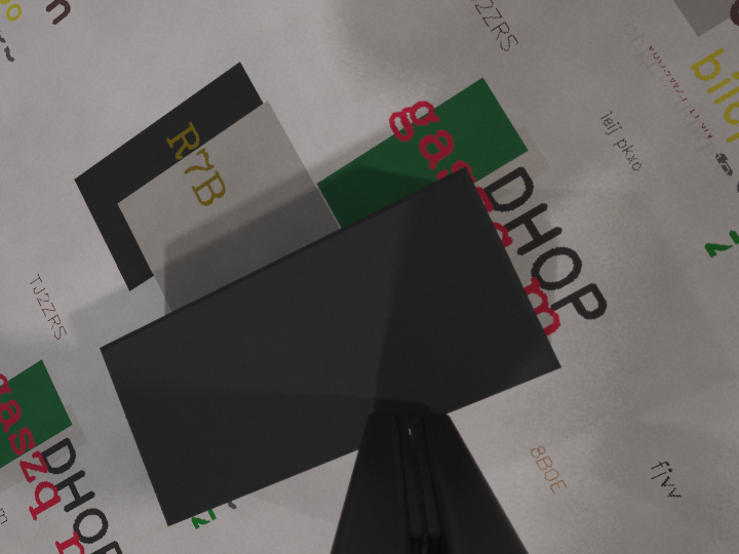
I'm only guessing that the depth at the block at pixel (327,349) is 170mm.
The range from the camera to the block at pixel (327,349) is 137mm.
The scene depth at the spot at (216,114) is 180mm.
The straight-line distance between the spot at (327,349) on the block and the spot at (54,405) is 114mm.
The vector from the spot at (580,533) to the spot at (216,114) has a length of 163mm.
